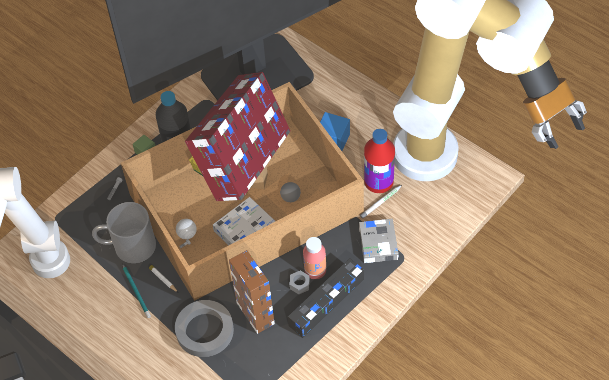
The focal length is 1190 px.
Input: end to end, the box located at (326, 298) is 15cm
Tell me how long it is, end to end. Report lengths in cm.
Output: It's 15 cm, as stated.
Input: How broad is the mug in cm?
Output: 10 cm
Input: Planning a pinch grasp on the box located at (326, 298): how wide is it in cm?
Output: 4 cm
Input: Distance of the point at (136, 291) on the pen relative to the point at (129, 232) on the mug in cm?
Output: I get 12 cm.
